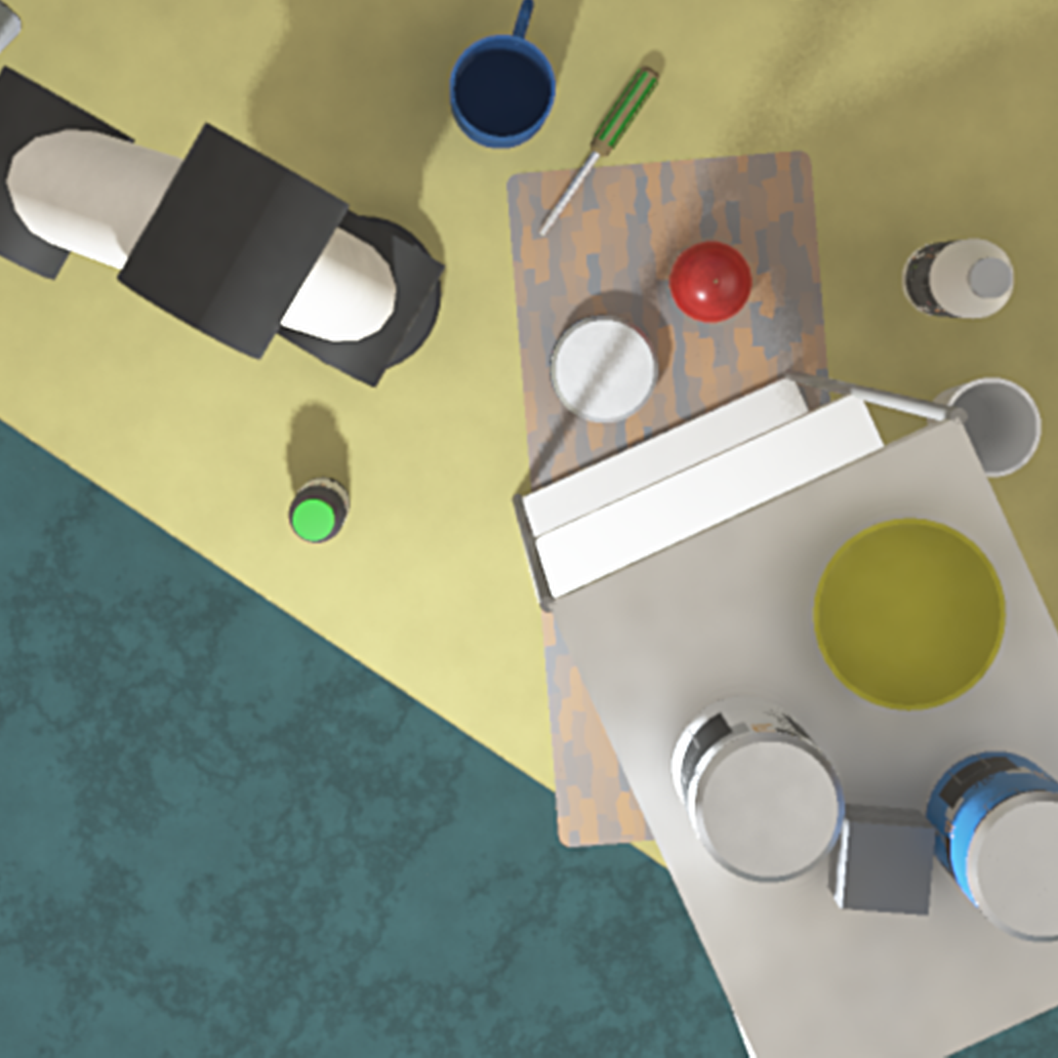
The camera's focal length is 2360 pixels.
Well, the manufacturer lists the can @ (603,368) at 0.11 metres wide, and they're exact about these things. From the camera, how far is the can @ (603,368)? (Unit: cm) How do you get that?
Physical size ≈ 11.0 cm, as given
Opposite edges: (550, 369), (657, 369)
Size in pixels = 657 − 550 = 107 px
Distance = focal length × physical size / size in pixels = 2360 × 11.0 / 107 = 242.6 cm
